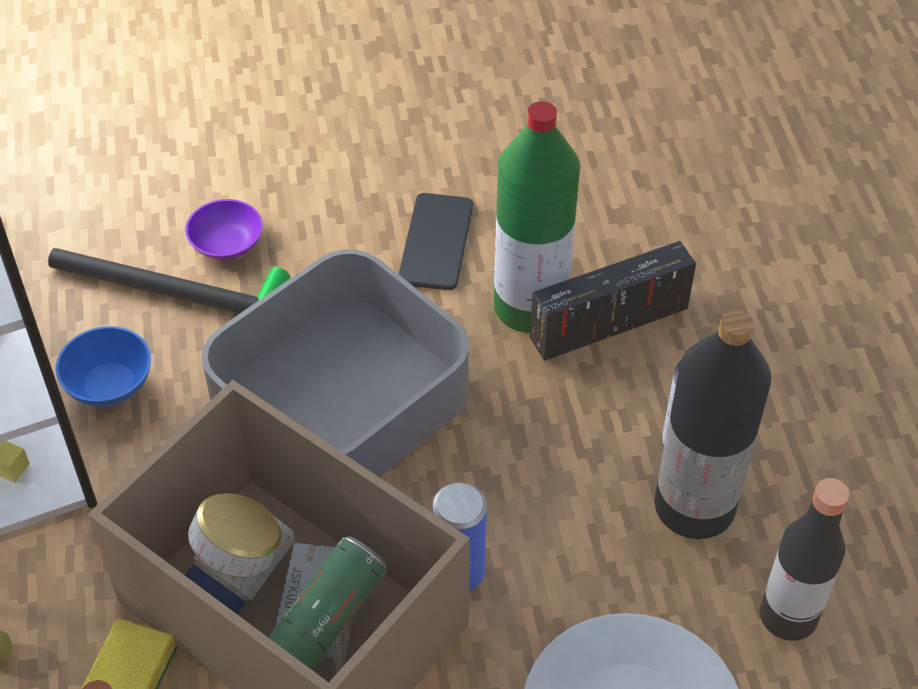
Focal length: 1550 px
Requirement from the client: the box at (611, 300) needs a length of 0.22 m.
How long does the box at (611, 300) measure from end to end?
~0.2 m.
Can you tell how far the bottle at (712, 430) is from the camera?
~1.48 m.
